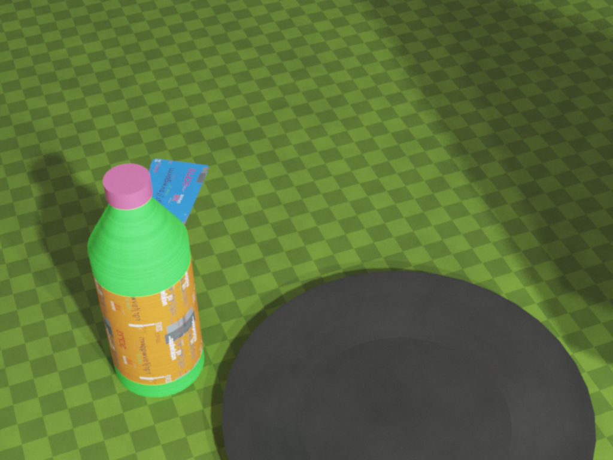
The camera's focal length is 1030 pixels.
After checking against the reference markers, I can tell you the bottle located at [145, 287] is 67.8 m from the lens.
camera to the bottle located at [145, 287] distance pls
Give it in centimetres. I think there's been a mix-up: it looks like 67.8 centimeters, not 67.8 m.
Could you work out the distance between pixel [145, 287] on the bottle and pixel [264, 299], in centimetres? Just about 16.8 centimeters.
